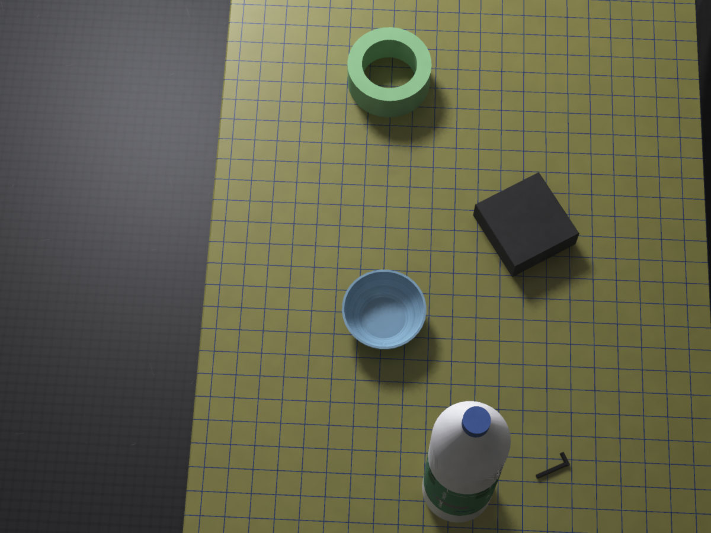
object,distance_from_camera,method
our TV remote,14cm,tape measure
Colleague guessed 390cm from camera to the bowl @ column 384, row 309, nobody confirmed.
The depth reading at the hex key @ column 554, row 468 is 183cm.
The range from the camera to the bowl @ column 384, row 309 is 191cm.
